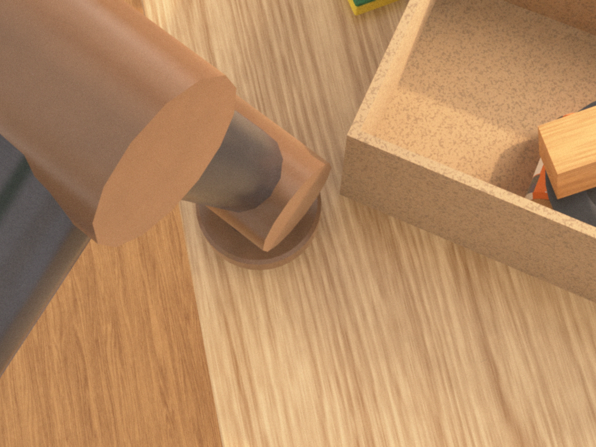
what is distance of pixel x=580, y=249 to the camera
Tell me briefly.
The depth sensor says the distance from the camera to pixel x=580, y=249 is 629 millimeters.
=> Measured from the camera, pixel x=580, y=249 is 629 millimeters away.
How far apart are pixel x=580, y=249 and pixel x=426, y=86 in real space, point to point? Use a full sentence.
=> A string stretched from pixel x=580, y=249 to pixel x=426, y=86 would measure 261 millimeters.
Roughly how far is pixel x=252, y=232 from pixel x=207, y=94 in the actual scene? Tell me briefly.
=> Going straight from pixel x=252, y=232 to pixel x=207, y=94 covers 304 millimeters.
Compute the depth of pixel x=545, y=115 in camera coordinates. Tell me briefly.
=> The camera depth at pixel x=545, y=115 is 790 millimeters.
